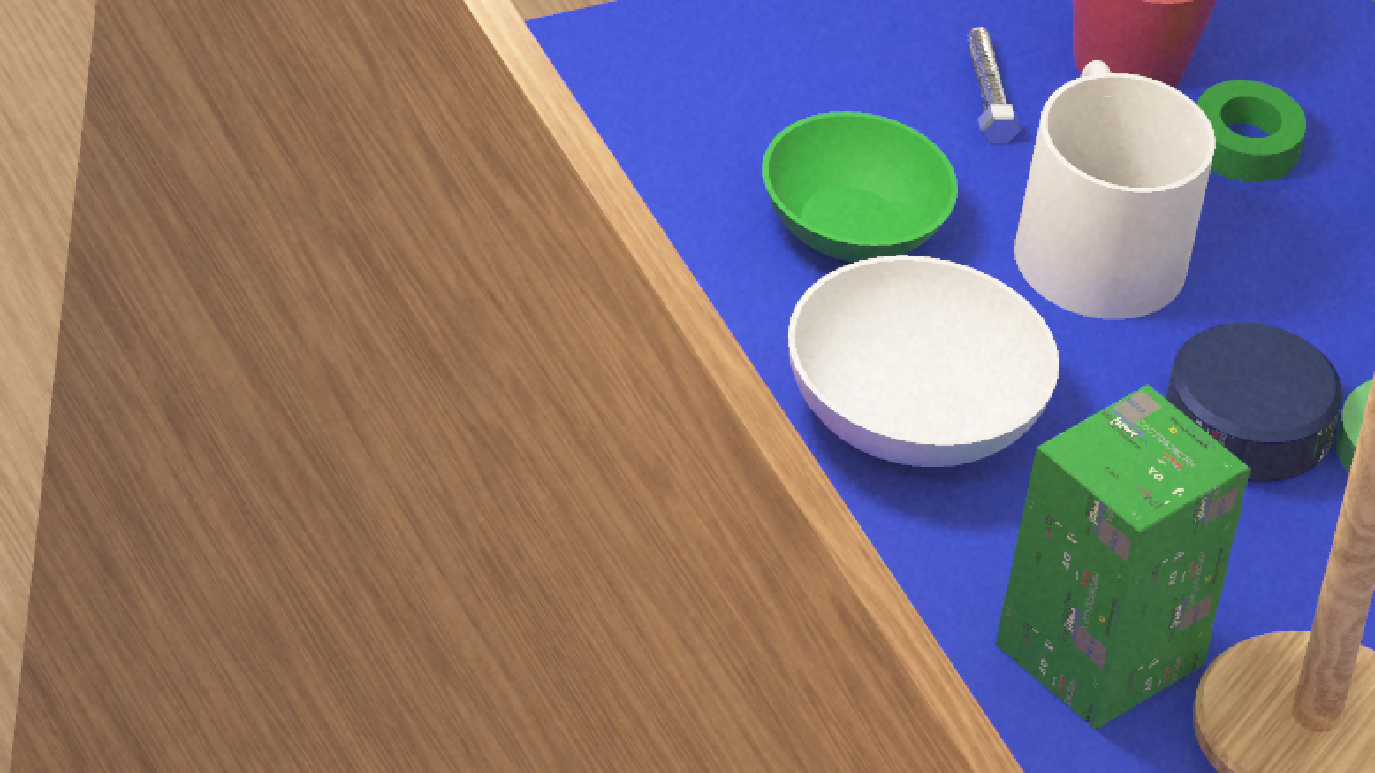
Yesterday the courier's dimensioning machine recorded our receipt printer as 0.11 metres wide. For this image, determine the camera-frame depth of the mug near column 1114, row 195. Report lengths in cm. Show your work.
True size ~ 8.6 cm
Edge pixels: (1030, 174), (1199, 212)
Apparent size = sqrt((1199 - 1030)**2 + (212 - 174)**2) = 173 px
Focal length ~ 9000 px
Depth = focal length * true size / apparent size = 9000 * 8.6 / 173 = 447.4 cm
